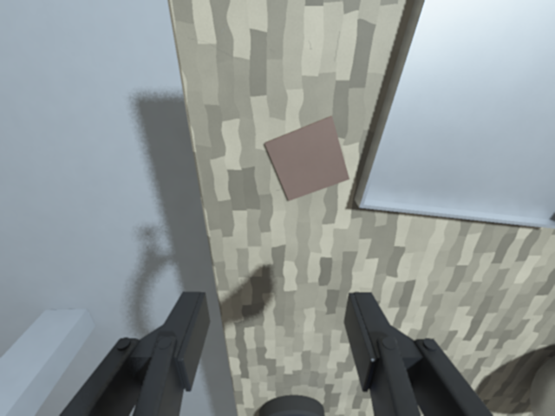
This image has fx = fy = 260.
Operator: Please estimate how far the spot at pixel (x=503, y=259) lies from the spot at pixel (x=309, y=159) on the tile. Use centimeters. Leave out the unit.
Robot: 20.6
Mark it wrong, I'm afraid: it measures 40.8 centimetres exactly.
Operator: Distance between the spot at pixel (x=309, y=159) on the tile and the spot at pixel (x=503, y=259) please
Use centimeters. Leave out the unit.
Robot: 40.8
